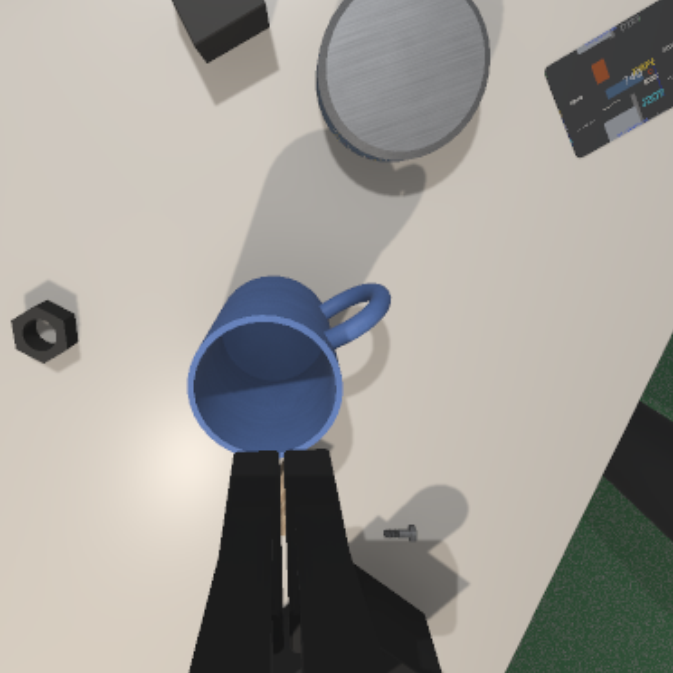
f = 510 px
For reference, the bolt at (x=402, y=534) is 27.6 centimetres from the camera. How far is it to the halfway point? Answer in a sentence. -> That comes to 13.8 centimetres.
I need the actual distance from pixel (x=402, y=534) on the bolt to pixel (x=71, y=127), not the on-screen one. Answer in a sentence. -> I get 25.6 centimetres.
